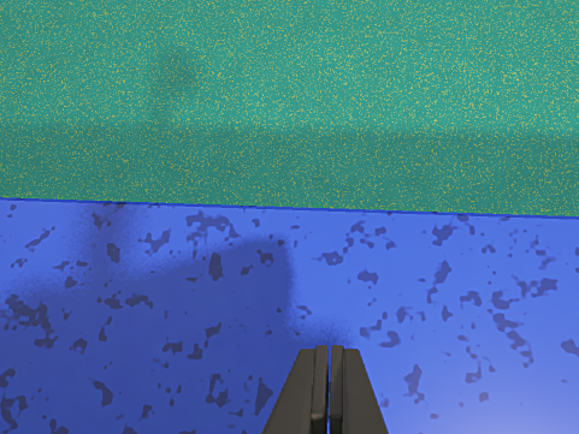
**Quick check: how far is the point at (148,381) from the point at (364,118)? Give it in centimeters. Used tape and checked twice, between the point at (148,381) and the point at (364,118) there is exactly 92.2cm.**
92.2cm

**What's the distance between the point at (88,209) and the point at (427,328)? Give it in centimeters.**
14.5cm

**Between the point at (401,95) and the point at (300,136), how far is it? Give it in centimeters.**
24.3cm

